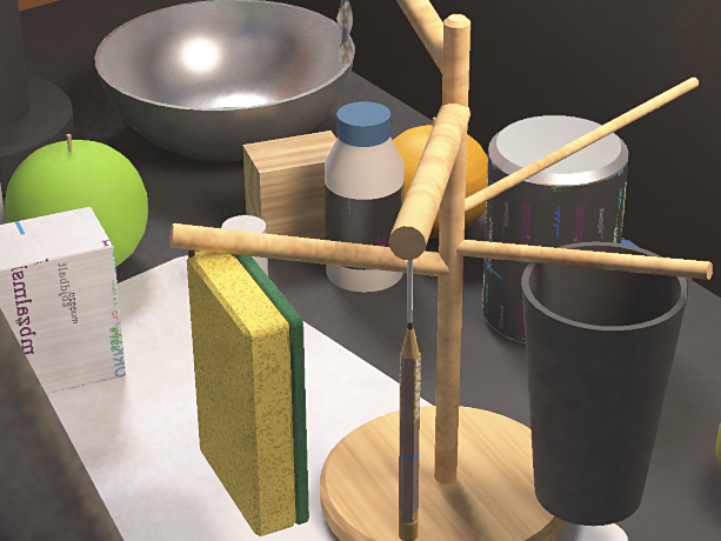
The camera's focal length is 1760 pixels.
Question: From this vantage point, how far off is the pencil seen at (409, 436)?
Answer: 668 millimeters

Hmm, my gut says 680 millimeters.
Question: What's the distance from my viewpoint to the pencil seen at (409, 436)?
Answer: 668 millimeters

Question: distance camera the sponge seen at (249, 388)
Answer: 728 millimeters

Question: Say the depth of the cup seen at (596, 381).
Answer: 735 millimeters

